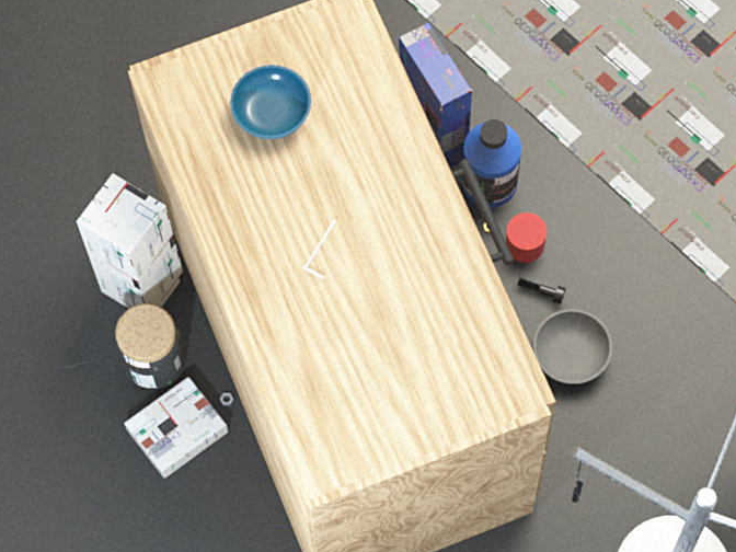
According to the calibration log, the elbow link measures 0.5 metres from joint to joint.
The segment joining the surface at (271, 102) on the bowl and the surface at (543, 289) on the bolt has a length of 0.45 metres.
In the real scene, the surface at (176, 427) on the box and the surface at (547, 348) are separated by 0.42 metres, point to point.
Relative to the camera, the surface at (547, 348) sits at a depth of 2.5 metres.
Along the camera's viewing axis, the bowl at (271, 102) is 2.24 metres out.
